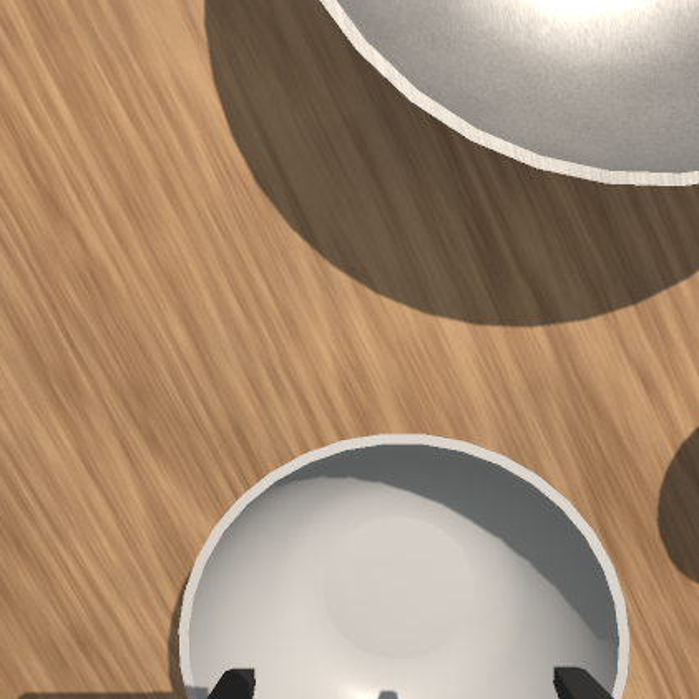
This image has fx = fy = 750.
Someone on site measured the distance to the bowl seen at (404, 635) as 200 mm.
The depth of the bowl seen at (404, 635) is 200 mm.
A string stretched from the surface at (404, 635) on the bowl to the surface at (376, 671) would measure 13 mm.
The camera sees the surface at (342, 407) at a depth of 196 mm.
